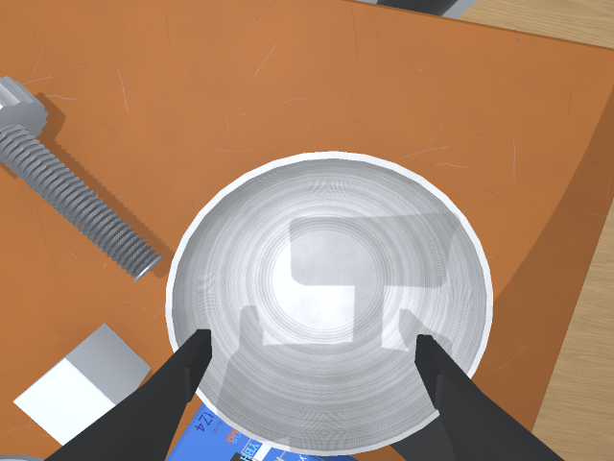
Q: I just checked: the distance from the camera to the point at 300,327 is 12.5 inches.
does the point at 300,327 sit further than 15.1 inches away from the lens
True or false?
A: False
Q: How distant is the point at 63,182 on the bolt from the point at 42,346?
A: 6.4 inches
